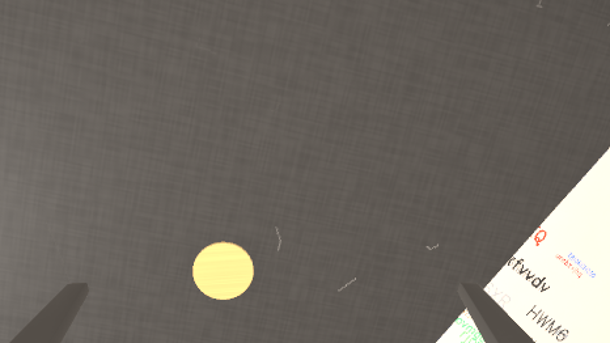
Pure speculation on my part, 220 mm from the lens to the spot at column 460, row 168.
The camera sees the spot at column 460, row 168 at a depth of 183 mm.
